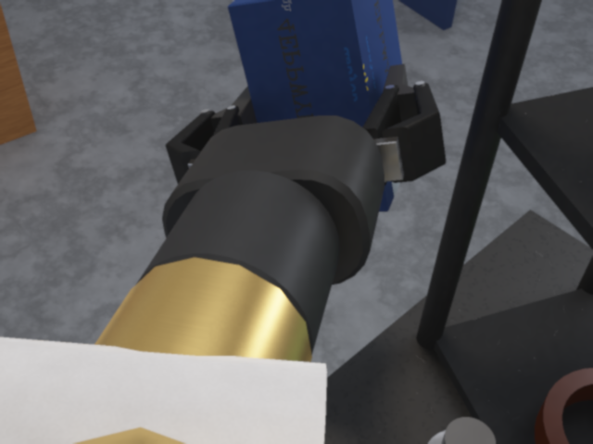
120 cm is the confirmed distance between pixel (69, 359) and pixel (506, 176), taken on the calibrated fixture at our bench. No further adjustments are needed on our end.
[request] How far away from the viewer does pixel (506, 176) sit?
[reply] 126.1 cm
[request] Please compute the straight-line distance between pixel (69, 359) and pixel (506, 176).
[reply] 120 cm
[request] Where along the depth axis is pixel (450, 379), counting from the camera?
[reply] 42.2 cm
